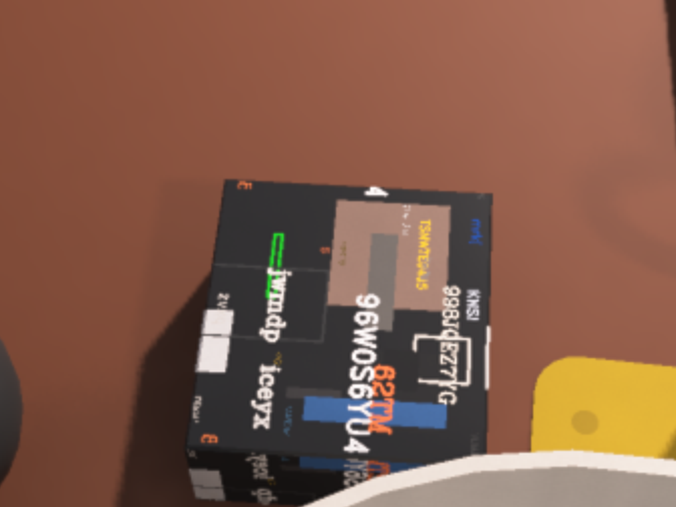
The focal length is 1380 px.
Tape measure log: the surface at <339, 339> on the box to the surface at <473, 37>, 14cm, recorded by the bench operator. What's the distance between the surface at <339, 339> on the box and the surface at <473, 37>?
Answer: 14cm.
